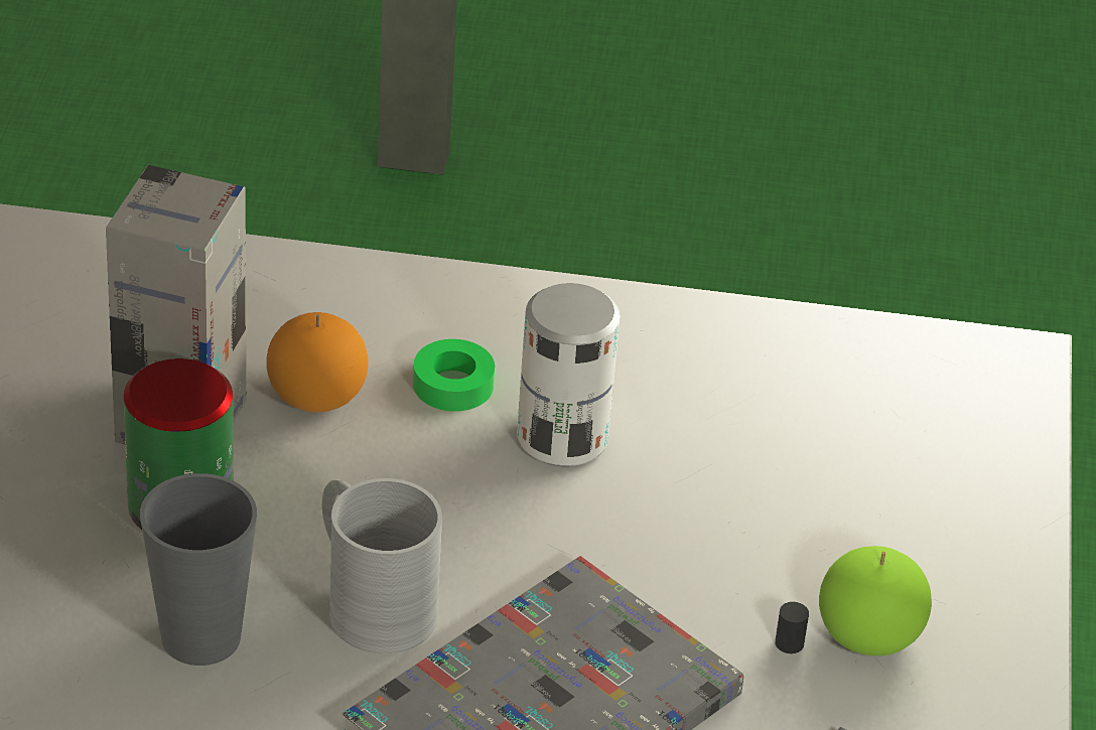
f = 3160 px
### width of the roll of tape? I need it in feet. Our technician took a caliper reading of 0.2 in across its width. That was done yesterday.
Roughly 0.2 feet. The 0.2 in figure must have the wrong number or unit.

